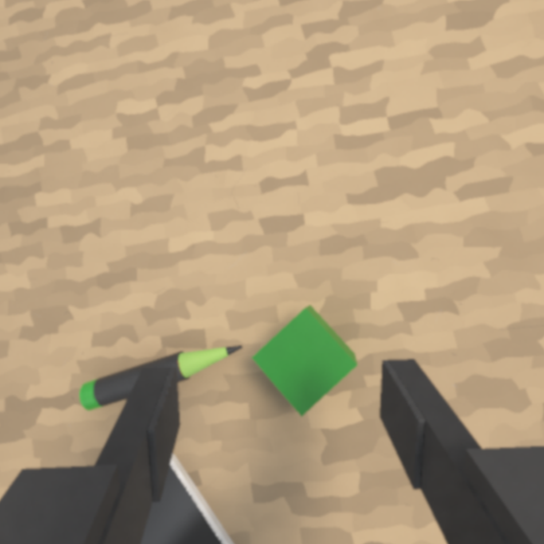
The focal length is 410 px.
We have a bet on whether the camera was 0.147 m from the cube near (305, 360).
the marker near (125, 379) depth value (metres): 0.257
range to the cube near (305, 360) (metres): 0.219
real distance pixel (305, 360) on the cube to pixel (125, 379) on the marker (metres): 0.114
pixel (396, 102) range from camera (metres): 0.254
